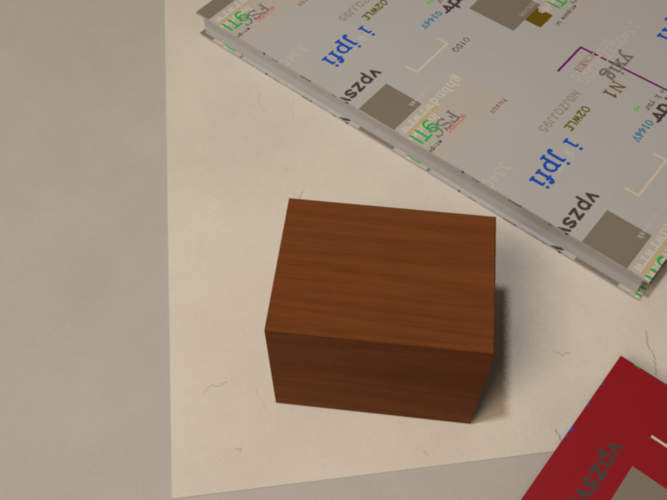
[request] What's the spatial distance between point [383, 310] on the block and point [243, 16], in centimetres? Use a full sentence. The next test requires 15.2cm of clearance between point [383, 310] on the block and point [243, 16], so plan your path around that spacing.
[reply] Going straight from point [383, 310] on the block to point [243, 16] covers 16.1cm.
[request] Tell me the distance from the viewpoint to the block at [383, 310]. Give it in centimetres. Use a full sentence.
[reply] Measured from the camera, the block at [383, 310] is 20.7cm away.
